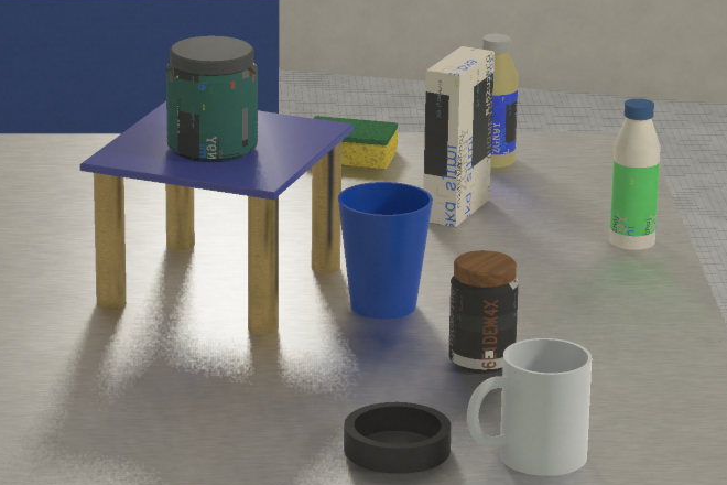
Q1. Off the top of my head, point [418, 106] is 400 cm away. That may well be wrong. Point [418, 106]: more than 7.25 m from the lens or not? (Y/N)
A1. N

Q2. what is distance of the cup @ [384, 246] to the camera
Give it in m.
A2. Approx. 2.74 m

